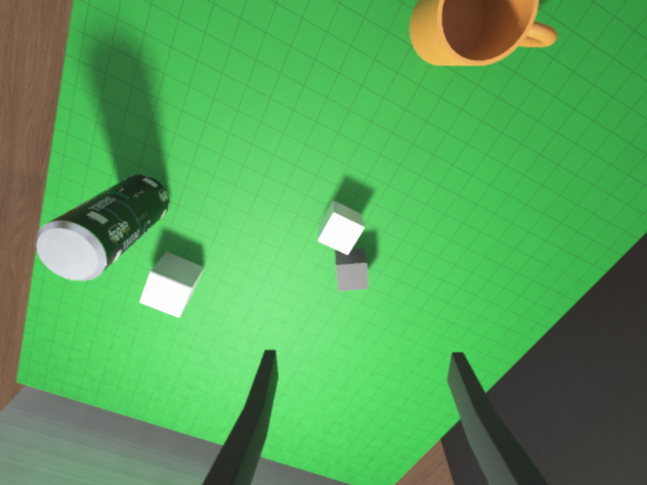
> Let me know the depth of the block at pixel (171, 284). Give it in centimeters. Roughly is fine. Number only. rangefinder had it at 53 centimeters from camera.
53
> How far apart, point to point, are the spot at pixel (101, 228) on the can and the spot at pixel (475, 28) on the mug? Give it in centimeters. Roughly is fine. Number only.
49
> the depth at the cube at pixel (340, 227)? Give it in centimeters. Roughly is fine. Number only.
50
